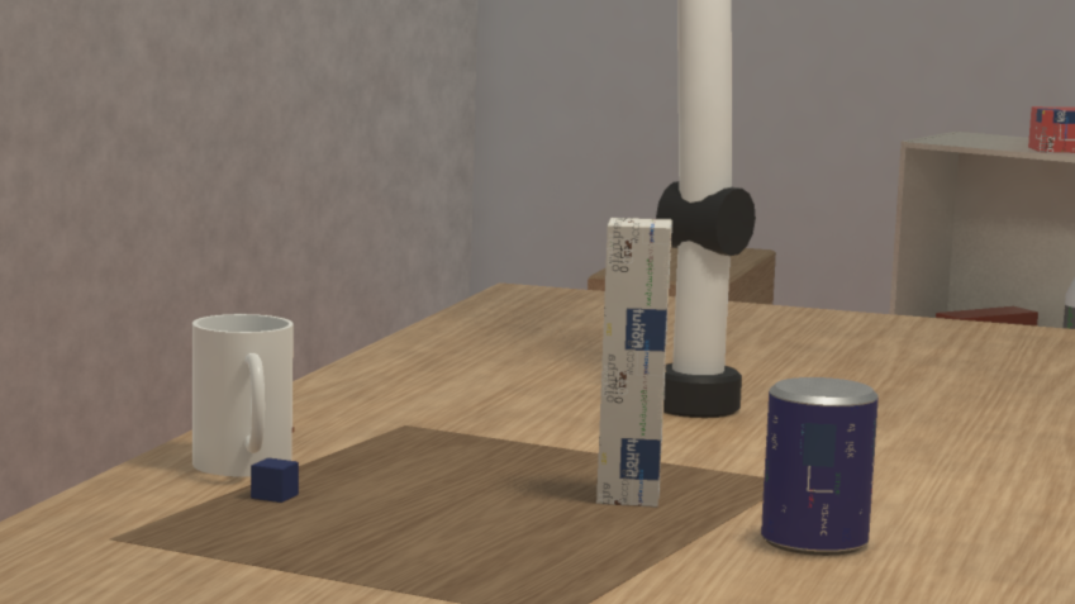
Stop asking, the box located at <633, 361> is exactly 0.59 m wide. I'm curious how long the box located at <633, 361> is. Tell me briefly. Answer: Around 0.21 m, longest side.
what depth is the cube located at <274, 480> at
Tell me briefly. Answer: 1.73 m.
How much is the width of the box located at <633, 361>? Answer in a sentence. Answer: 0.59 m can't be right. It looks like about 0.04 m.
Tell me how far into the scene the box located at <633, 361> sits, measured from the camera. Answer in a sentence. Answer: The depth is 1.72 m.
